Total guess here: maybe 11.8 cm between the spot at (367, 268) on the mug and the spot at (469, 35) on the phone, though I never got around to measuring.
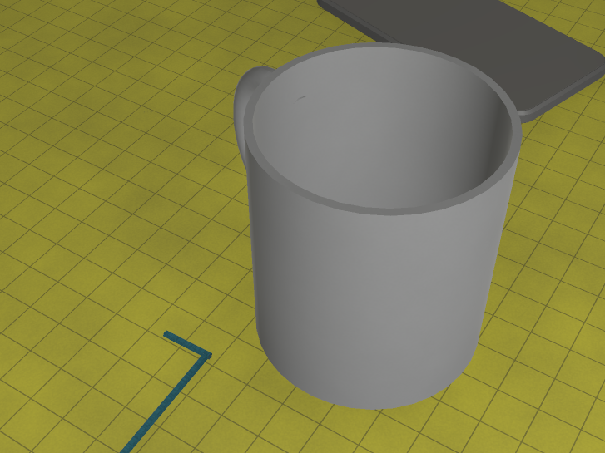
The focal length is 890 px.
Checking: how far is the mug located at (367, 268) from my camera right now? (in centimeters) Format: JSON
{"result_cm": 27.1}
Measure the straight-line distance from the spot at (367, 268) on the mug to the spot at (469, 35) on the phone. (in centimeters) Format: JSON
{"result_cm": 25.3}
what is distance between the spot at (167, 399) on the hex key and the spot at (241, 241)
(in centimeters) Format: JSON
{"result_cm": 8.6}
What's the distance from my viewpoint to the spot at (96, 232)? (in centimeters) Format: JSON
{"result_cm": 39}
